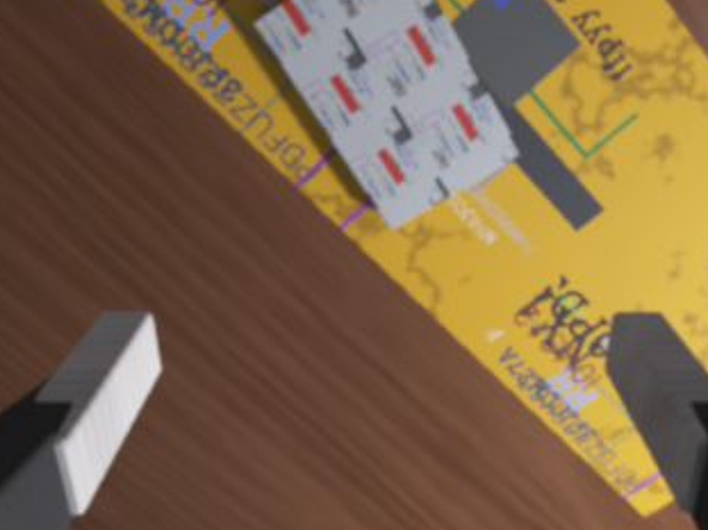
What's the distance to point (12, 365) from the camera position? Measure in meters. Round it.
0.49
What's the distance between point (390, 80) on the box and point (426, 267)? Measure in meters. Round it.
0.13
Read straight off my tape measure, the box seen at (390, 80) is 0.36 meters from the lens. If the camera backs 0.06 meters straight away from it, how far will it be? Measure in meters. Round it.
0.42
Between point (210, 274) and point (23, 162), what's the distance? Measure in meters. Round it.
0.13
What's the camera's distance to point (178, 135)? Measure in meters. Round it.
0.4
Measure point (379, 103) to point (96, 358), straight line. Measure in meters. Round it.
0.3
